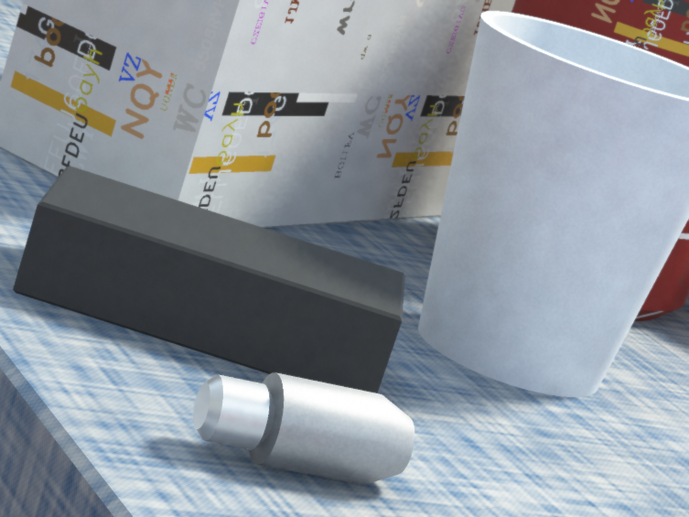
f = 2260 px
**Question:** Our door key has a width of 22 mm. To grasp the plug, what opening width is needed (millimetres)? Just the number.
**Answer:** 19

